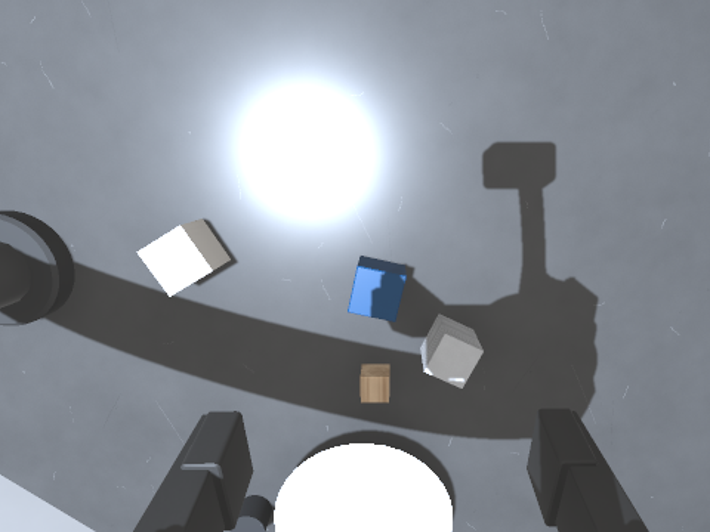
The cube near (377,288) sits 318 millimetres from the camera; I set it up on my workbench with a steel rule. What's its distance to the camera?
318 millimetres
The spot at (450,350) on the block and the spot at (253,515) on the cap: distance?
234 millimetres
